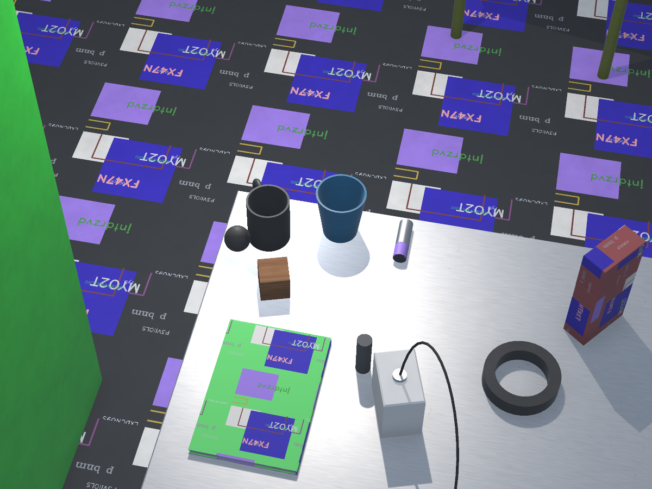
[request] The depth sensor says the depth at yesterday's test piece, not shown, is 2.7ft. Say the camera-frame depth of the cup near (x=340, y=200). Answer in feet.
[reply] 6.4ft
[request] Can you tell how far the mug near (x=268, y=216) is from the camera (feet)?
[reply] 6.1ft
